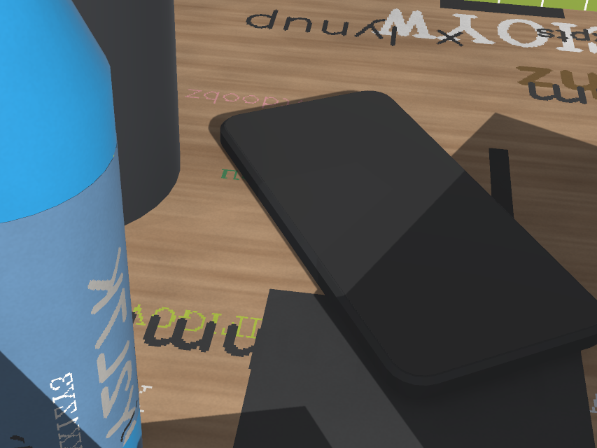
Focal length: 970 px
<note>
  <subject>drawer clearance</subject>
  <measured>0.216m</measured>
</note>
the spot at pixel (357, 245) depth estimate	0.301m
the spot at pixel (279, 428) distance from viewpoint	0.252m
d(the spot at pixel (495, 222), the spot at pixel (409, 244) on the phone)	0.032m
